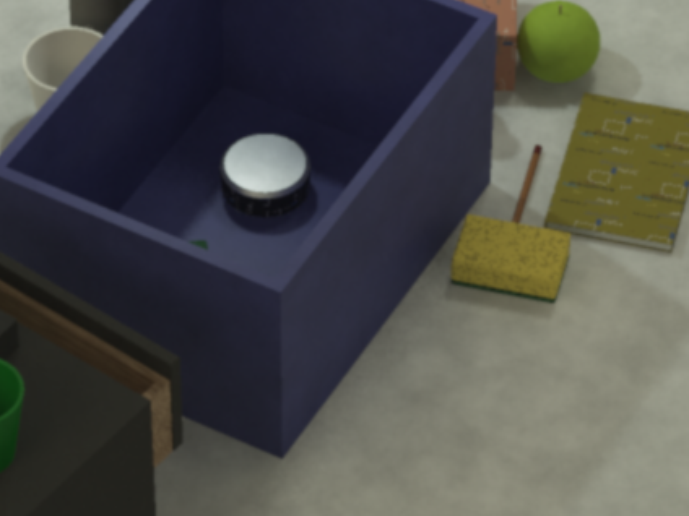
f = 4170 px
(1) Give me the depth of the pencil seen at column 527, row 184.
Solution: 397 cm.
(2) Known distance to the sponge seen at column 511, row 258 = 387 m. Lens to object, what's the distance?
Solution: I think there's been a mix-up: it looks like 387 cm, not 387 m.
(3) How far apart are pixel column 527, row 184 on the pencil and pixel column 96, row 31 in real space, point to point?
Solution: 45 cm.
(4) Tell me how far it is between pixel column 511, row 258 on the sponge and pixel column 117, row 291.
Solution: 39 cm.
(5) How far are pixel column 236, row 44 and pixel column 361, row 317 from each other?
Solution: 36 cm.
